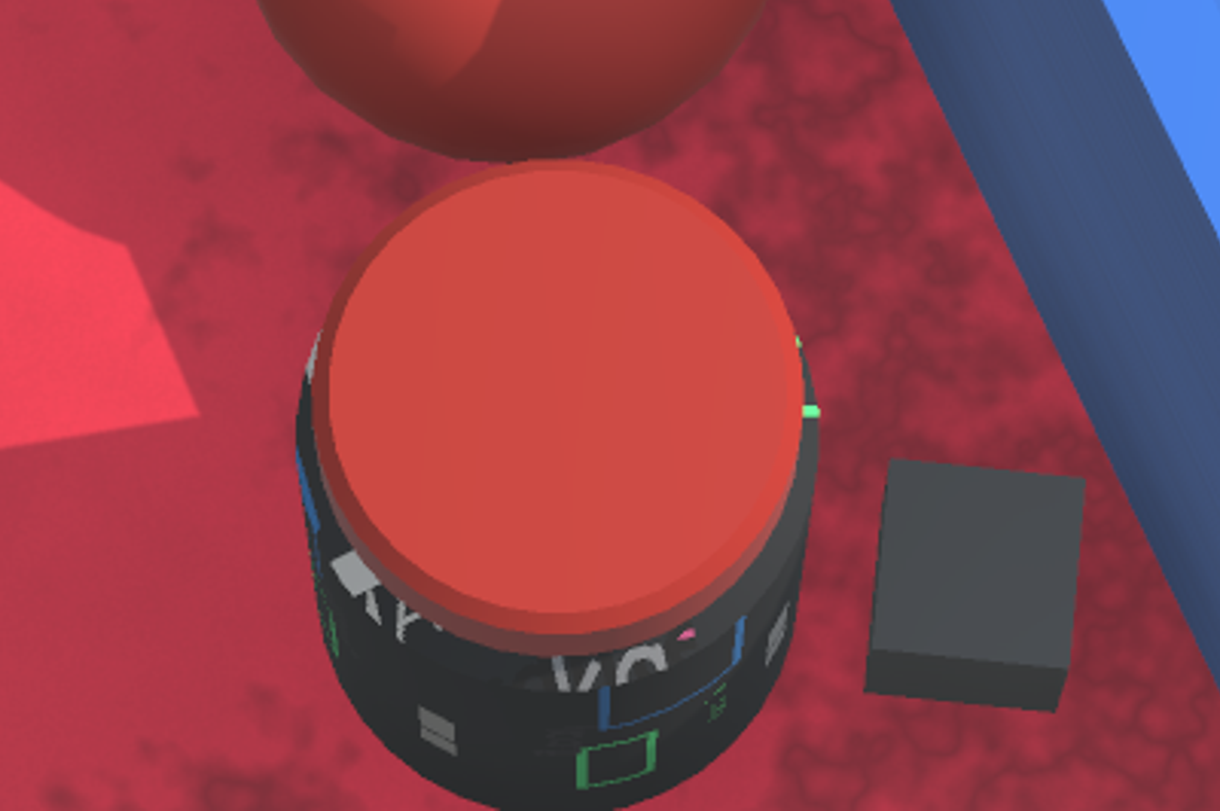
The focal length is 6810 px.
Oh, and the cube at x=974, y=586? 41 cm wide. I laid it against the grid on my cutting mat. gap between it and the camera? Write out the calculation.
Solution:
41 cm can't be right, so I'll go by the picture.
True size ≈ 2.4 cm
Opposite edges: (877, 576), (1074, 595)
Apparent size = √((1074 - 877)² + (595 - 576)²) = 198 px
Distance = focal length · true size / apparent size = 6810 · 2.4 / 198 = 82.5 cm
